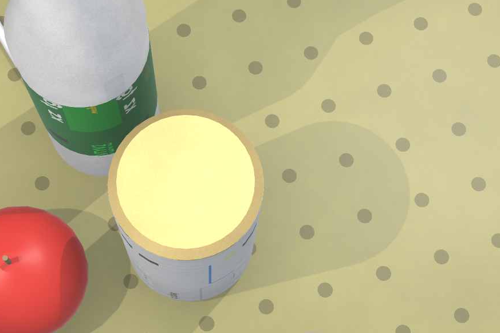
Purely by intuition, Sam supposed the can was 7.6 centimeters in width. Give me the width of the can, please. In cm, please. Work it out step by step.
Depth ≈ 46.2 cm
Edges: (118, 228), (263, 179)
Size in pixels = √((263 - 118)² + (228 - 179)²) = 153 px
Focal length ≈ 1100 px
True size = depth × size in pixels / focal length = 46.2 × 153 / 1100 = 6.4 cm
